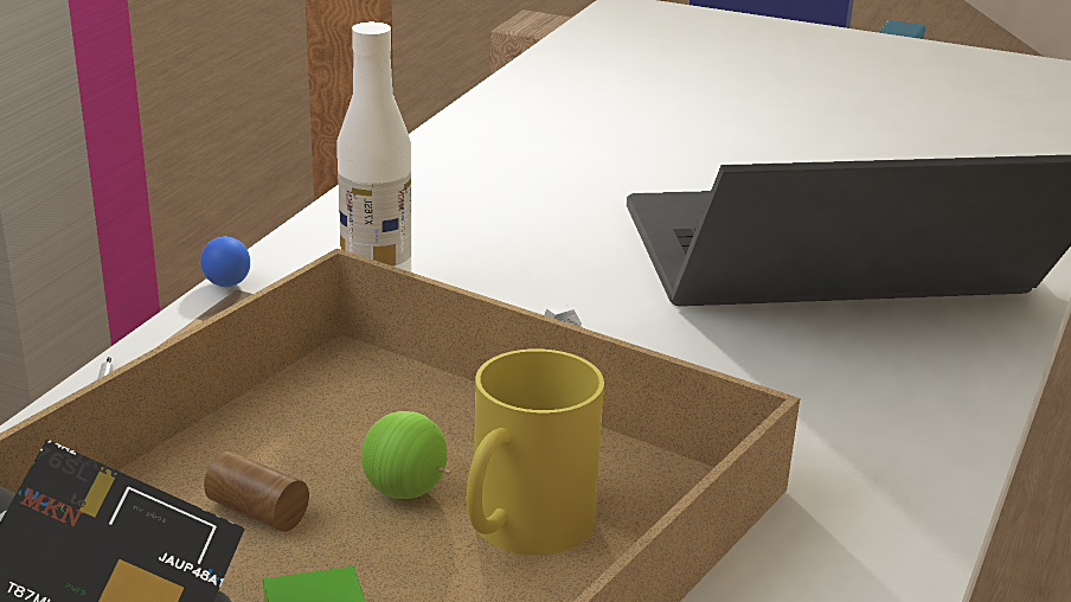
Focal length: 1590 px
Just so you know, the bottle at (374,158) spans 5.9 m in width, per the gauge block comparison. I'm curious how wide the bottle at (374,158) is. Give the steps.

5.9 m can't be right, so I'll go by the picture.
Depth: about 127.2 cm
Opposite edges: (337, 148), (410, 147)
Size in pixels = sqrt((410 - 337)^2 + (148 - 147)^2) = 73 px
True size = depth * size in pixels / focal length = 127.2 * 73 / 1590 = 5.8 cm
